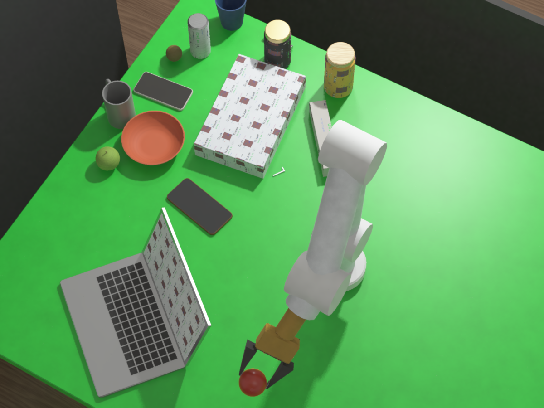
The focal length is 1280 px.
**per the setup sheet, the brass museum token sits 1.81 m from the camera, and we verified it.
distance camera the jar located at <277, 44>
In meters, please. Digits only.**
3.2

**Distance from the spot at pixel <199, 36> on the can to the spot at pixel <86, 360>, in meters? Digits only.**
0.88

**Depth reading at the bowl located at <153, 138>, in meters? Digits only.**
3.21

